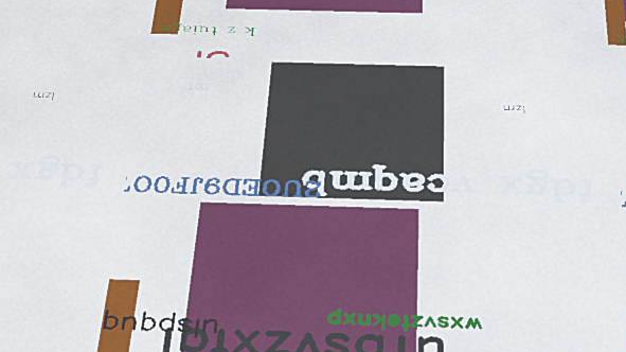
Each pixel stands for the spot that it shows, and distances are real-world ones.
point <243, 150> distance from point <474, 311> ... 6 cm
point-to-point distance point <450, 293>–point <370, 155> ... 4 cm
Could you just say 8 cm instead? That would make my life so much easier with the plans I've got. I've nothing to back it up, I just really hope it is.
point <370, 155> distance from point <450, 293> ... 4 cm
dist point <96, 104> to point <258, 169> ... 4 cm
